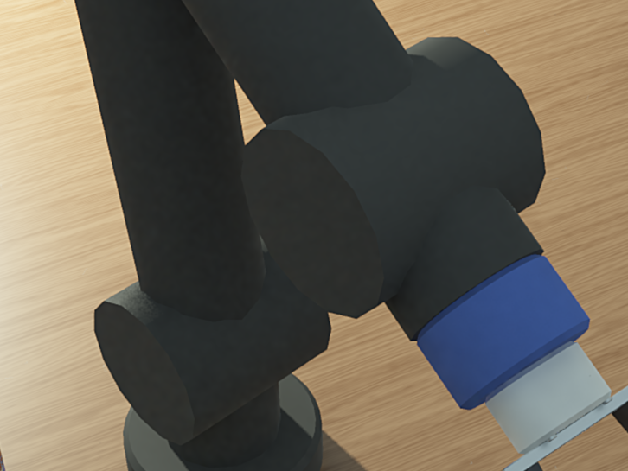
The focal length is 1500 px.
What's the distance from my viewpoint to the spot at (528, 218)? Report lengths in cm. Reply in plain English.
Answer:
It's 115.8 centimetres away.
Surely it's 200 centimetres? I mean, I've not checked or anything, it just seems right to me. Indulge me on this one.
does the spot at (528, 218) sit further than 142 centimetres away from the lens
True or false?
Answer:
False
